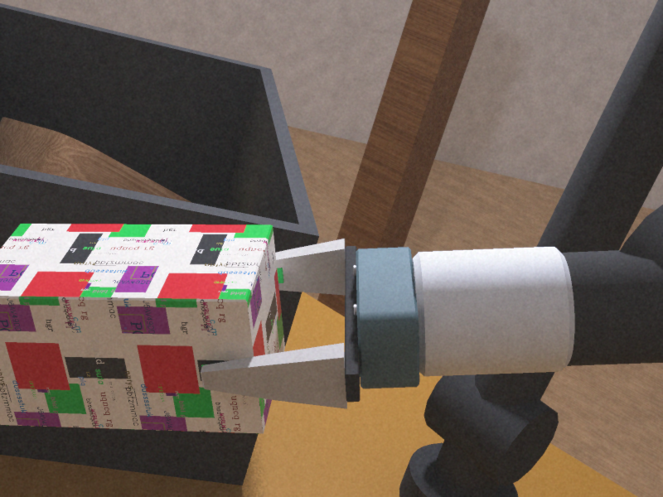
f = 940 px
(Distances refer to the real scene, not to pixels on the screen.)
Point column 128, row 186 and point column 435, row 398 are 0.301 m apart.
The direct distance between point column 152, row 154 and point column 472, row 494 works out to 0.498 m.
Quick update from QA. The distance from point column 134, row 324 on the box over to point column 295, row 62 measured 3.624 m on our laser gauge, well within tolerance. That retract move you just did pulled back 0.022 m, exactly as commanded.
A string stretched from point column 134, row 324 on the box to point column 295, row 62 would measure 3.624 m.
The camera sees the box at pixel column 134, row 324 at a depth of 0.413 m.
